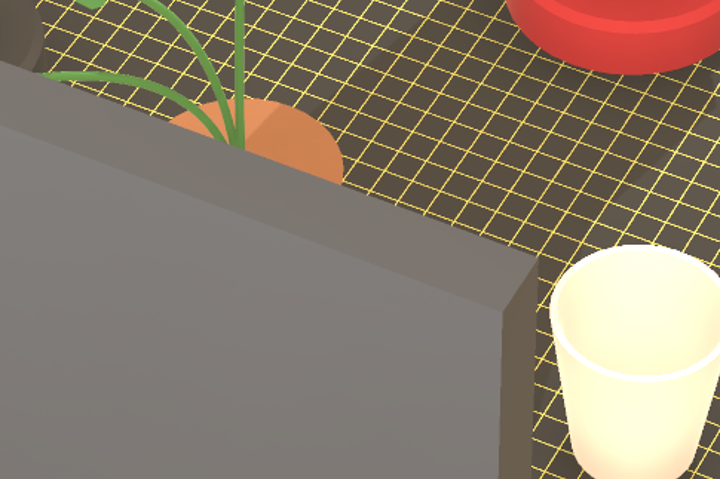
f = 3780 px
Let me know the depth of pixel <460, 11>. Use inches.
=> 71.9
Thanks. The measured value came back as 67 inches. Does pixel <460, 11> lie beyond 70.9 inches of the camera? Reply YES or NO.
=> NO
